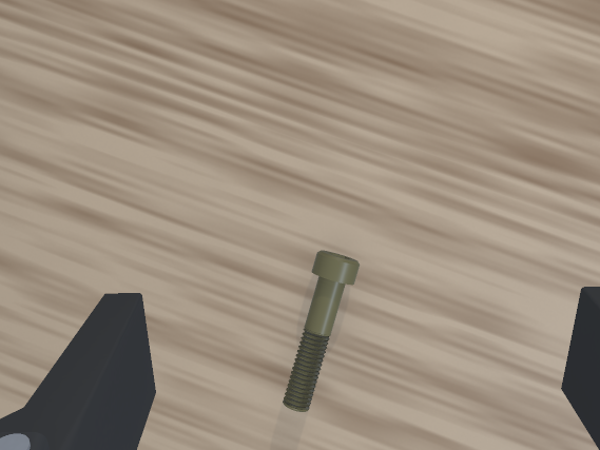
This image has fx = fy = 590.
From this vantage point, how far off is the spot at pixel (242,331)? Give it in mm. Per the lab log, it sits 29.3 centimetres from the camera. 293 mm
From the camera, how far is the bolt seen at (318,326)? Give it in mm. 274 mm
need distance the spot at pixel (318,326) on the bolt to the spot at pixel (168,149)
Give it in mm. 114 mm
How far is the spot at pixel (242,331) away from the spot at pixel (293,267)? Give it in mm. 41 mm
